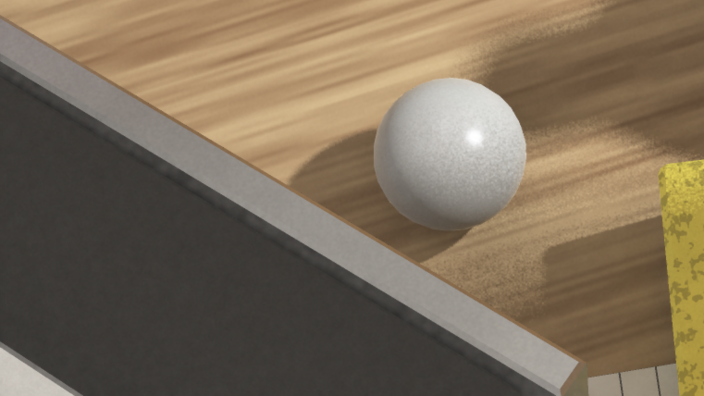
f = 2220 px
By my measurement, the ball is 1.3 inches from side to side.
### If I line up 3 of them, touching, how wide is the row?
3.9 inches

